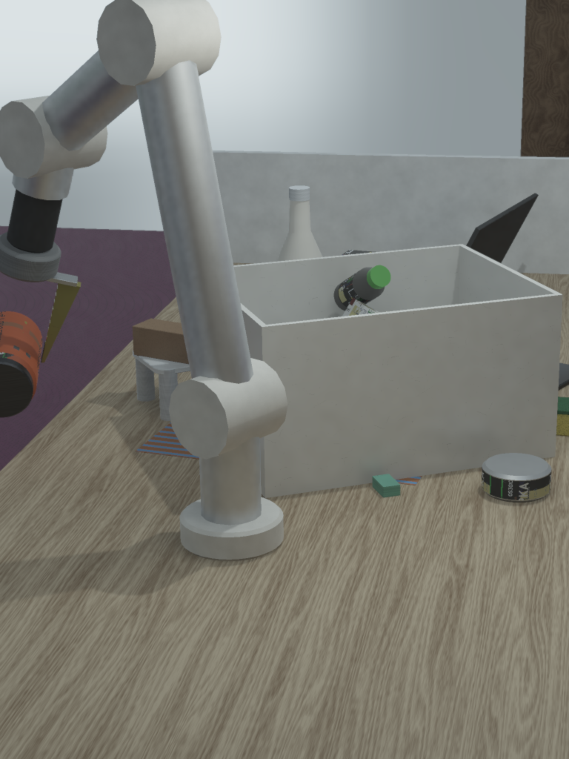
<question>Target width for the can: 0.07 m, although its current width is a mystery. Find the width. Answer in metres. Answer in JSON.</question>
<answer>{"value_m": 0.08}</answer>
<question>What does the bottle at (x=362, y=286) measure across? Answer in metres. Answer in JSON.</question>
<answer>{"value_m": 0.04}</answer>
